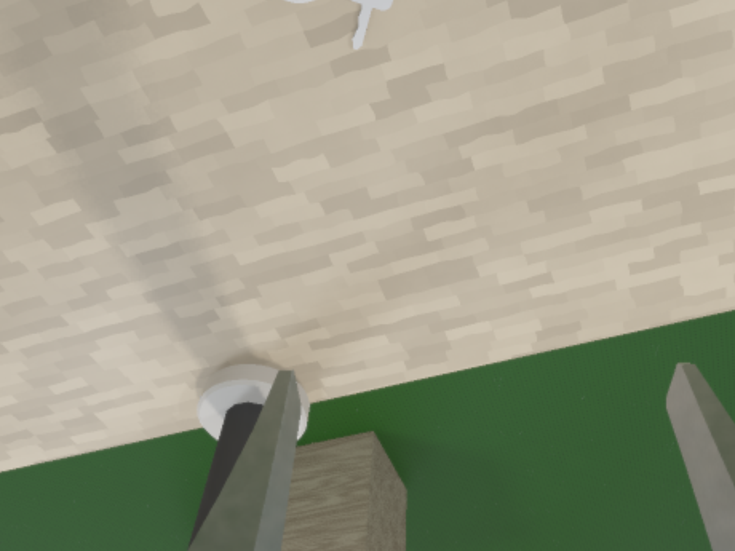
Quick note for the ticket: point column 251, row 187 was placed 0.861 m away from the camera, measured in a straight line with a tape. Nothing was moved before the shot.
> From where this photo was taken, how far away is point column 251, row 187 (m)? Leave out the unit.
0.861
